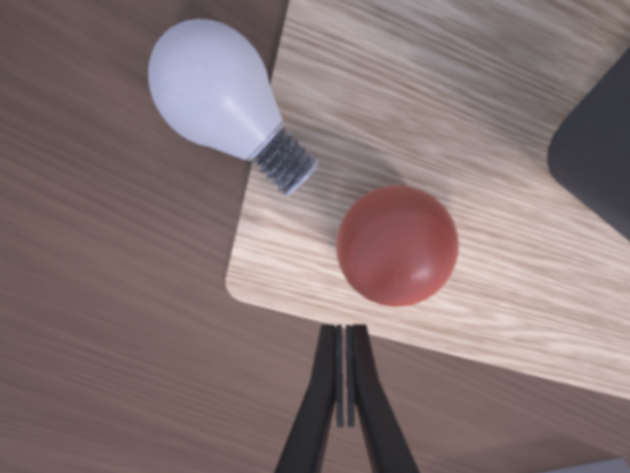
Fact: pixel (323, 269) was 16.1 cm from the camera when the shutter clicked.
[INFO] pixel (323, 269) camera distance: 16.1 cm
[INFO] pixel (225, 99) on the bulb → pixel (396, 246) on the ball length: 6.2 cm
